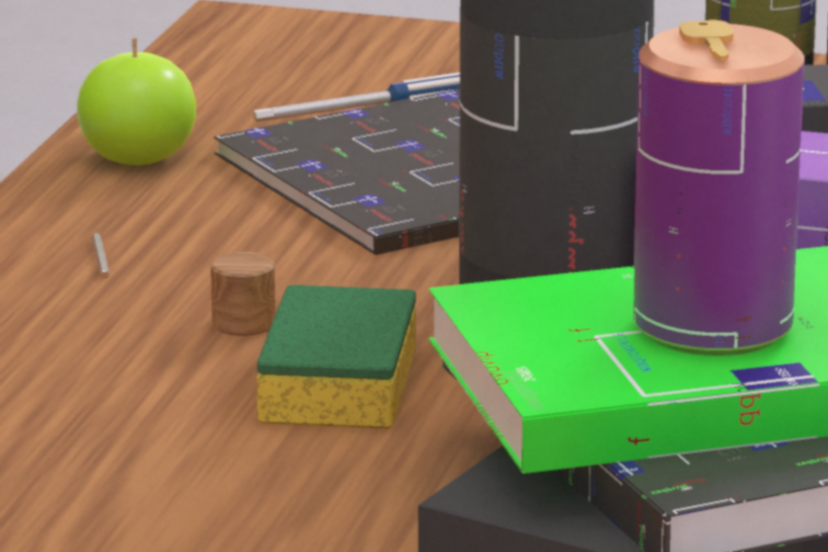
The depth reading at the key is 1.4m.
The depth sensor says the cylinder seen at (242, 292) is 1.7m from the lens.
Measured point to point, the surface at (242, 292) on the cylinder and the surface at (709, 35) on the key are 0.3m apart.
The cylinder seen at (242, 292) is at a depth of 1.7m.
